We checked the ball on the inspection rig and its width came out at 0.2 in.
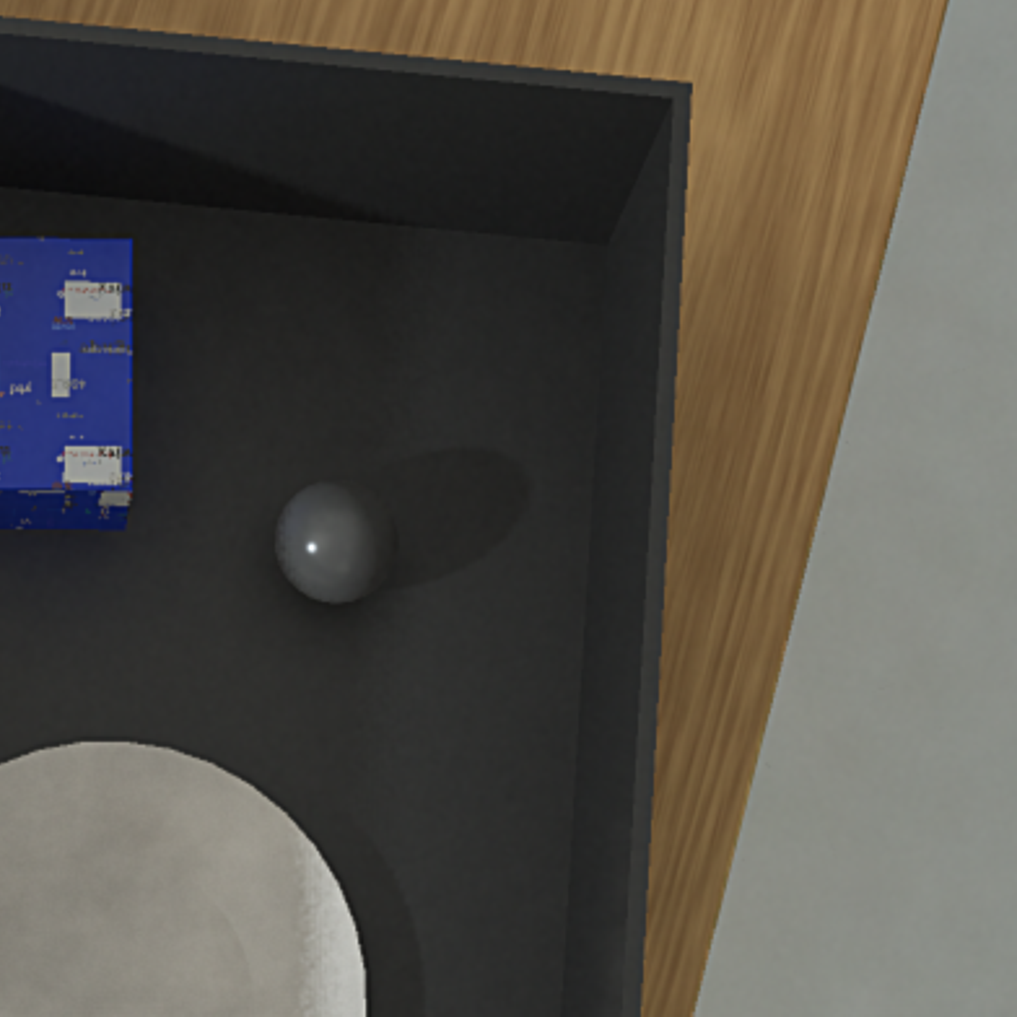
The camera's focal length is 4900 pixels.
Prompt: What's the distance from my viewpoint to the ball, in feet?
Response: 7.3 feet.

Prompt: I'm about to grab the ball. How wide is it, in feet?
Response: Roughly 0.2 feet. The 0.2 in figure must have the wrong number or unit.

